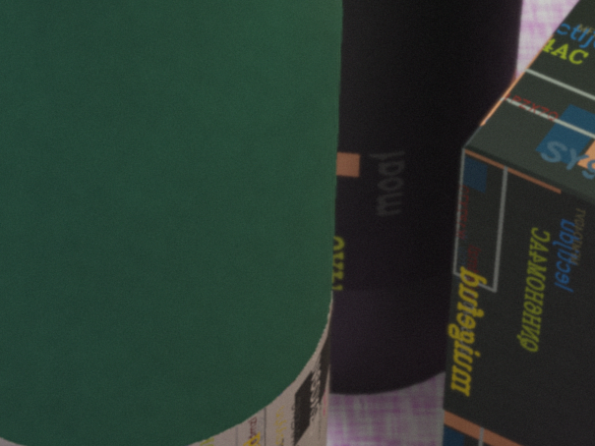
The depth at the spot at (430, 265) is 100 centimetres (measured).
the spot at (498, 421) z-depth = 89.4 centimetres
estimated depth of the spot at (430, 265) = 100 centimetres
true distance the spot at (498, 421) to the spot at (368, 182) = 10.2 centimetres
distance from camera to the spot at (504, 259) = 84.9 centimetres
